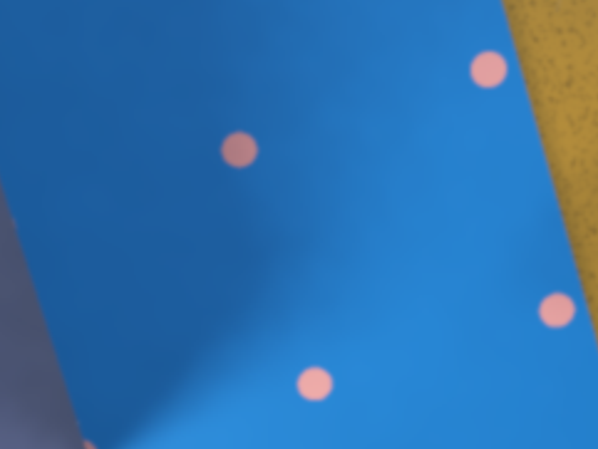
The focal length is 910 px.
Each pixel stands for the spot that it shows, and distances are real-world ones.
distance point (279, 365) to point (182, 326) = 2.5 centimeters
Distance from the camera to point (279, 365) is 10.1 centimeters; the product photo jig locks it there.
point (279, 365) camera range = 10.1 centimeters
